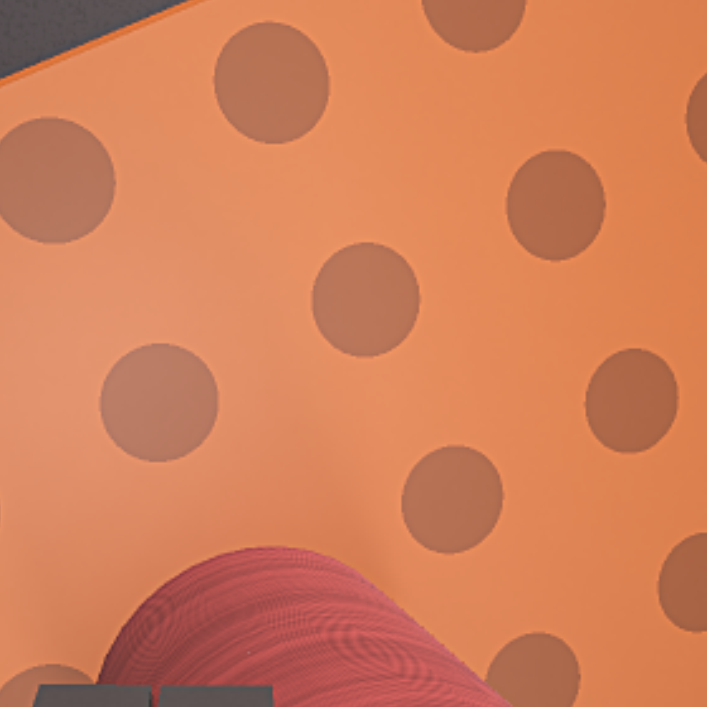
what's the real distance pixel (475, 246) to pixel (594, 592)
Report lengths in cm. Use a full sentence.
Taking depth into account, pixel (475, 246) and pixel (594, 592) are 10.5 cm apart.
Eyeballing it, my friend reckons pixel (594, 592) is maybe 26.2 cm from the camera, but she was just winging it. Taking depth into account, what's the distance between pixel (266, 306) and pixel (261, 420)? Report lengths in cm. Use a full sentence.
The 3D distance between pixel (266, 306) and pixel (261, 420) comes to 2.9 cm.
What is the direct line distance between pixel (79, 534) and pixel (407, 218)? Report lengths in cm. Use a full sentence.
The direct distance between pixel (79, 534) and pixel (407, 218) works out to 11.6 cm.
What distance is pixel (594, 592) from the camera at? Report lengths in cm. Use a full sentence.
The distance between the lens and pixel (594, 592) is 28.1 cm.
